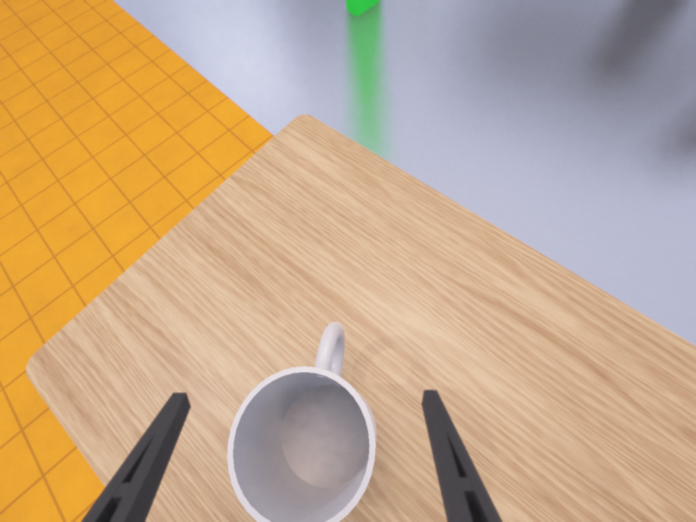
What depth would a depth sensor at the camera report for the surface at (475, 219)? about 34.3 centimeters
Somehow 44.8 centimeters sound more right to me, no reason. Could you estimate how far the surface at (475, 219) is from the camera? about 34.3 centimeters
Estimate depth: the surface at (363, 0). about 142.8 centimeters
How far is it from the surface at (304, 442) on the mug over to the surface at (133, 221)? about 28.8 centimeters
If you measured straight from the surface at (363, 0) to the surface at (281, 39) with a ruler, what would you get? about 36.9 centimeters
